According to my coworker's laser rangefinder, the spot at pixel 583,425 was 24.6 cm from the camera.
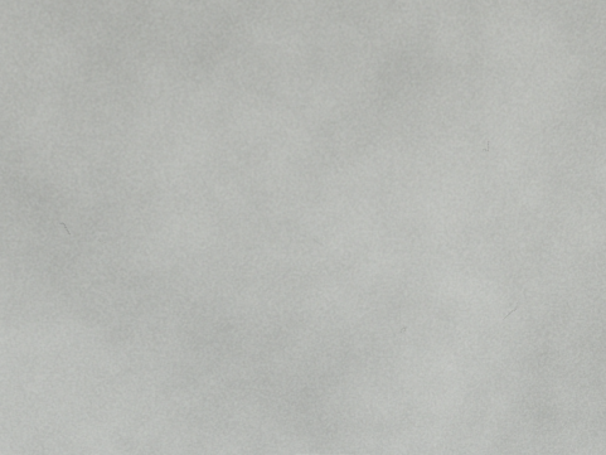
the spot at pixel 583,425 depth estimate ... 24.6 cm.
